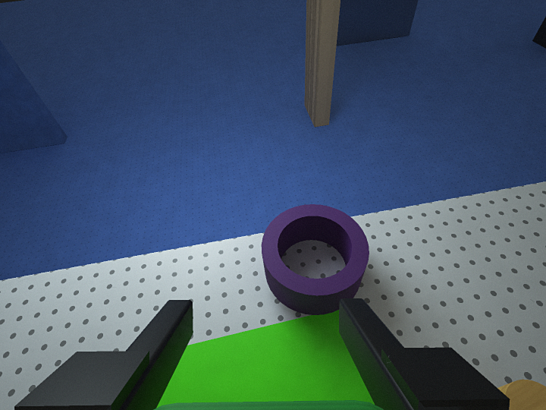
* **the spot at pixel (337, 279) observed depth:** 28.9 centimeters.
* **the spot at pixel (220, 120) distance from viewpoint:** 171.1 centimeters.
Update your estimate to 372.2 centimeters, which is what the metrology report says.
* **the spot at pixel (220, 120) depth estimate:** 372.2 centimeters.
